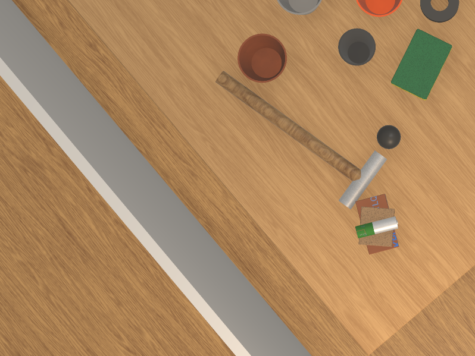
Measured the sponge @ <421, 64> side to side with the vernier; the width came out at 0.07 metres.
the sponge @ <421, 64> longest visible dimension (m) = 0.11
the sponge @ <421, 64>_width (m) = 0.07
